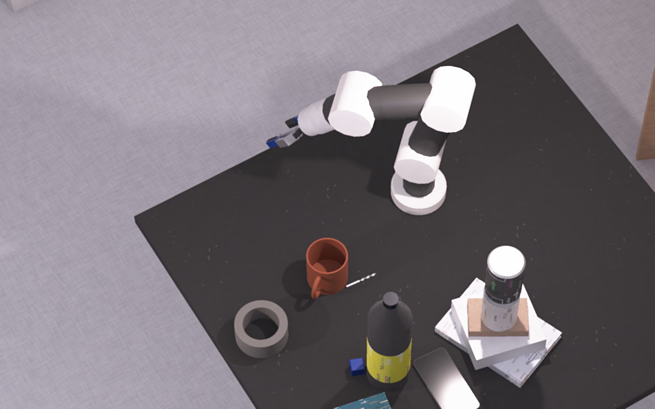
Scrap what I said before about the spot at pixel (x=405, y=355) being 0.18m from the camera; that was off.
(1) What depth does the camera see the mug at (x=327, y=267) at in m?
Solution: 4.42m
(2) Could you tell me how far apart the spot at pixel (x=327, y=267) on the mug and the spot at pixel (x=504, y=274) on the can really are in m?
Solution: 0.5m
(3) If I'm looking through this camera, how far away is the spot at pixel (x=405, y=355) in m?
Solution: 4.16m
